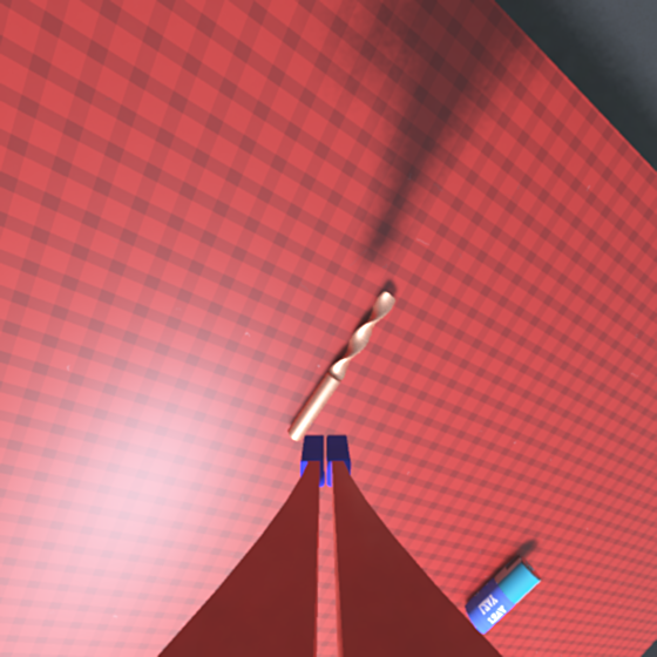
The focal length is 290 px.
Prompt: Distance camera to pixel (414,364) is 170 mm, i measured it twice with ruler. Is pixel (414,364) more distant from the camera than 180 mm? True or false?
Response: False.

